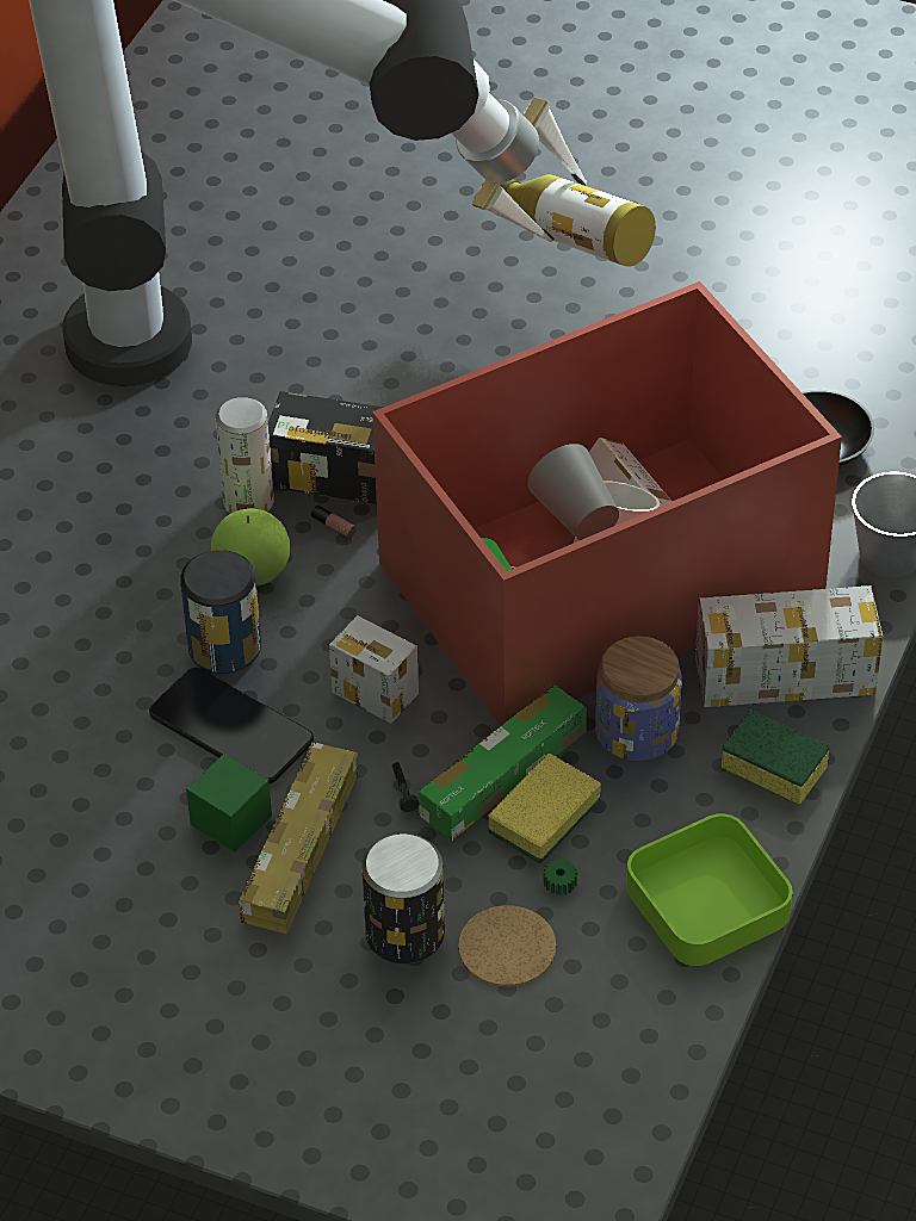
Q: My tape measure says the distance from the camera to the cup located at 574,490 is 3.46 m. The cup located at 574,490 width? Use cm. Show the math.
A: Distance ≈ 346.0 cm (your figure)
Edges: (546, 507), (601, 478)
Apparent size = √((601 - 546)² + (507 - 478)²) = 62 px
Focal length ≈ 3260 px
True size = distance × apparent size / focal length = 346.0 × 62 / 3260 = 6.6 cm
